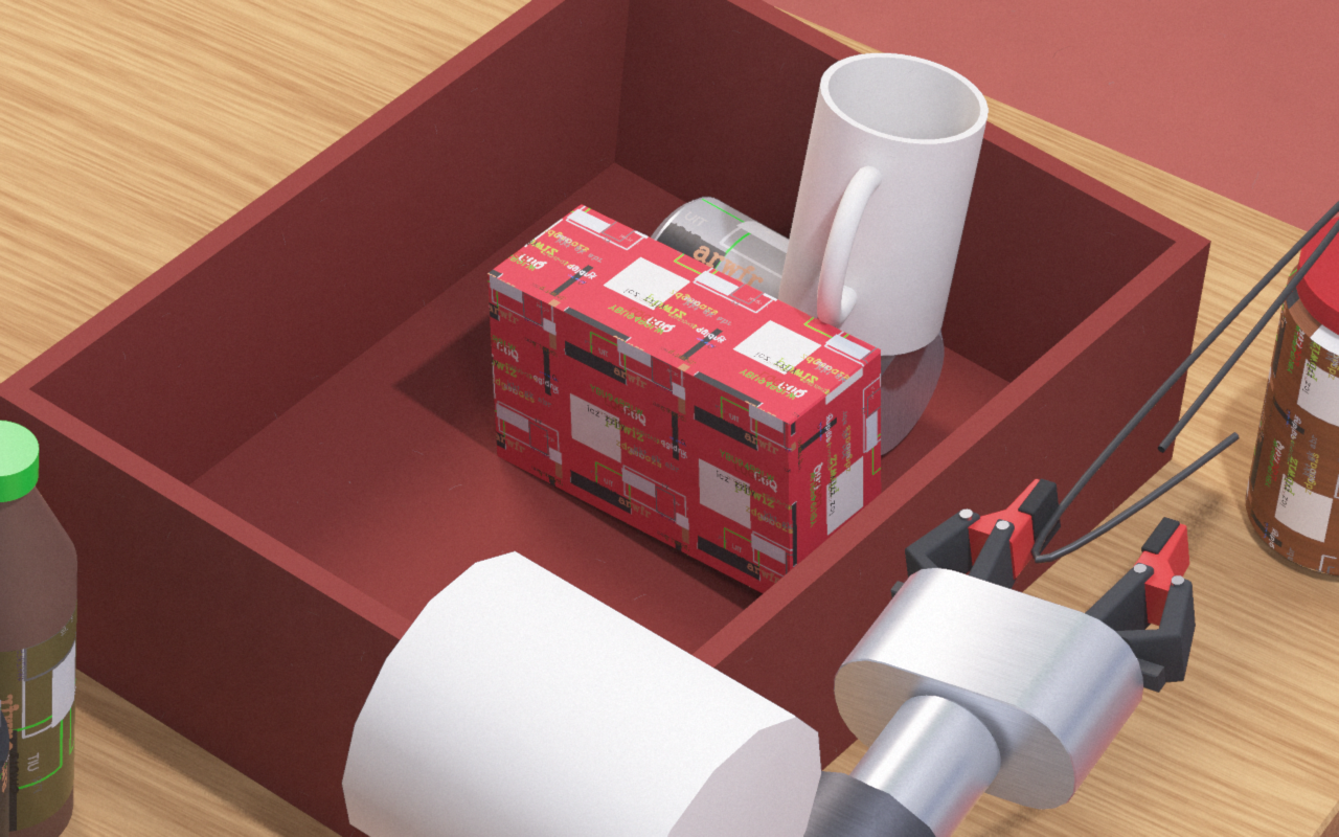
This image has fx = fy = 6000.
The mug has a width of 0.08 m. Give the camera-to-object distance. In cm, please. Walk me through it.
True size = 8.0 cm (your figure)
Edge pixels: (800, 184), (964, 220)
Apparent size = √((964 - 800)² + (220 - 184)²) = 168 px
Distance from the camera = focal length · true size / apparent size = 6000 · 8.0 / 168 = 285.7 cm
